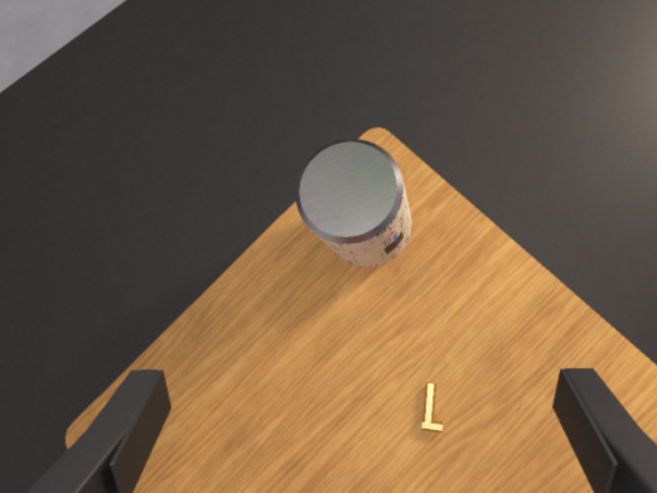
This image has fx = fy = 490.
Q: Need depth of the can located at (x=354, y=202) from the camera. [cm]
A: The can located at (x=354, y=202) sits about 32.4 centimetres away.
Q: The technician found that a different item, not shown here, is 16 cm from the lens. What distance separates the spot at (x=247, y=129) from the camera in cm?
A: The camera is 47.7 centimetres from the spot at (x=247, y=129).
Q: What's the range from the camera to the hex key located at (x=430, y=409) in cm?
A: Depth: 38.7 centimetres.
